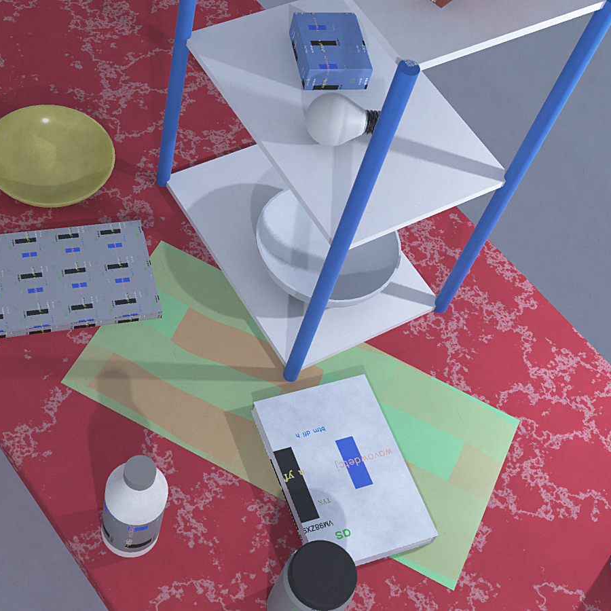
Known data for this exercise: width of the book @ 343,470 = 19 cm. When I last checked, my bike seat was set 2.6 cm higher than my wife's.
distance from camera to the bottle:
134.3 cm.
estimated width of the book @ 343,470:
19 cm.
